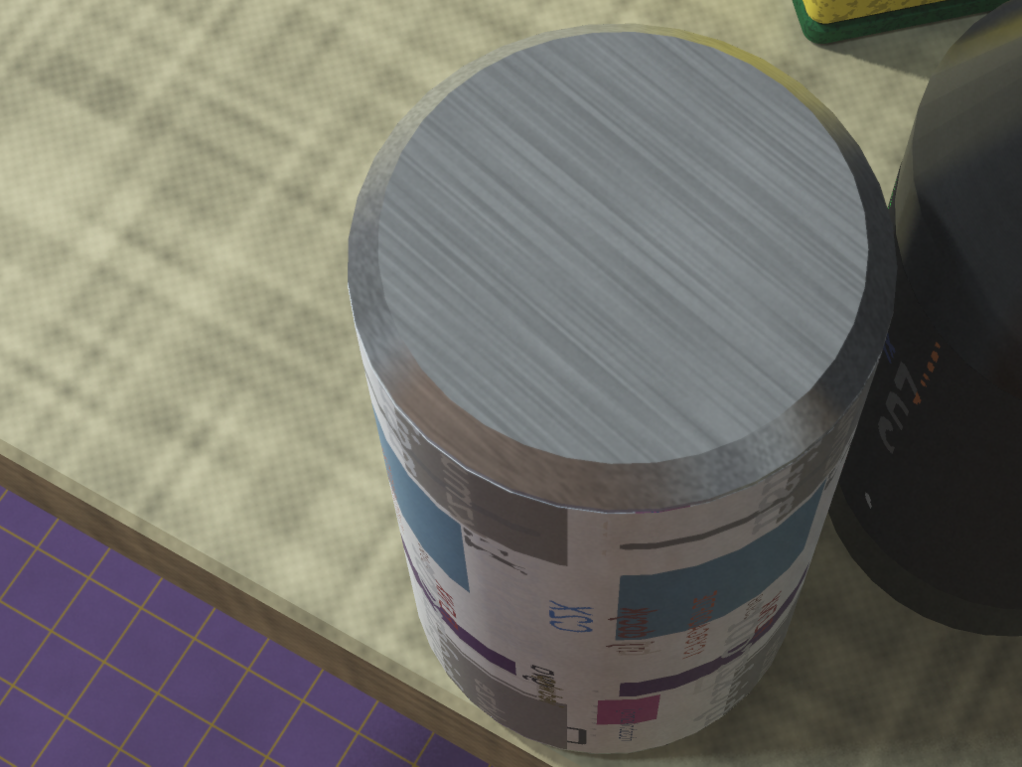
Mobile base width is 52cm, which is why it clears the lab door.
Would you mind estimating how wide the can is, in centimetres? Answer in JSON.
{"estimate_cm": 6.5}
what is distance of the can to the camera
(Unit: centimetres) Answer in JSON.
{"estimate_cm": 22.7}
